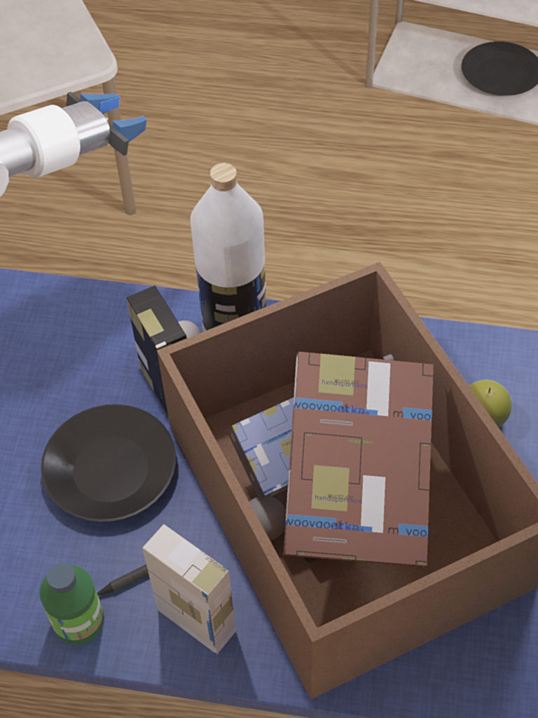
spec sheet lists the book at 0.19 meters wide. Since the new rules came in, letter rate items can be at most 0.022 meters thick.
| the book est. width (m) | 0.19 |
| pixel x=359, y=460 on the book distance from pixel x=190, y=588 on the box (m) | 0.29 |
